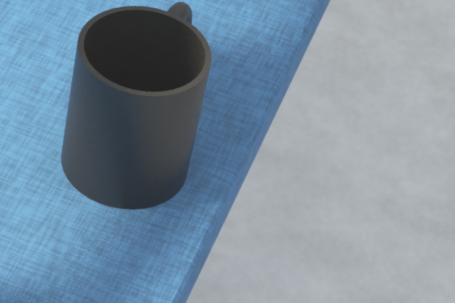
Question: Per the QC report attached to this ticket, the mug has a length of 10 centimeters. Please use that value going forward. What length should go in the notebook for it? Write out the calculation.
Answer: Physical size ~ 10.0 cm (your figure)
So the length is 10.0 cm.
